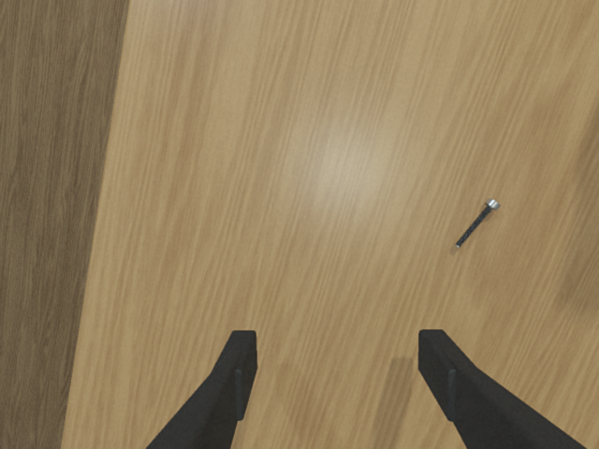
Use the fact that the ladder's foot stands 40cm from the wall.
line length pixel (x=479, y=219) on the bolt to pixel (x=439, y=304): 4cm.
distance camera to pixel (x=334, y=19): 14cm.
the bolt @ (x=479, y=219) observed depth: 14cm.
